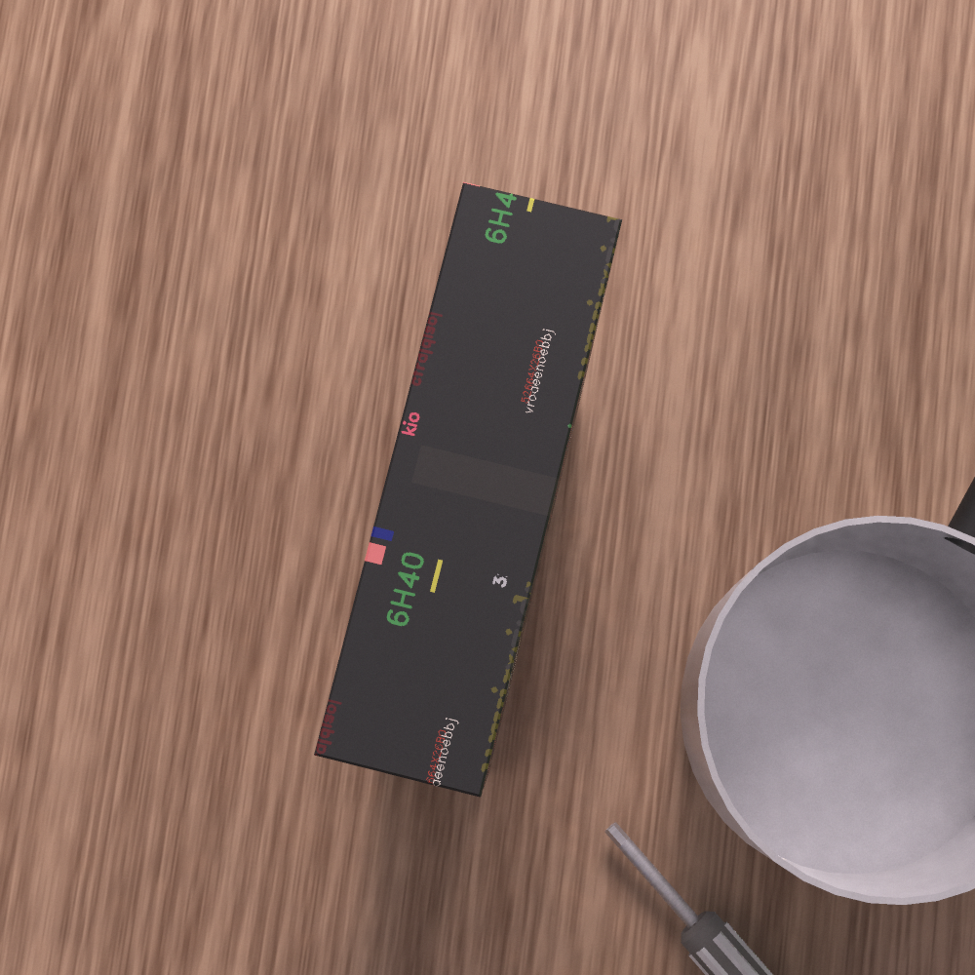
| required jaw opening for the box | 5.4 cm |
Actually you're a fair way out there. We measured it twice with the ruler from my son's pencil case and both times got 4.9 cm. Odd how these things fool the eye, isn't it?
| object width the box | 4.9 cm |
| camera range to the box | 48 cm |
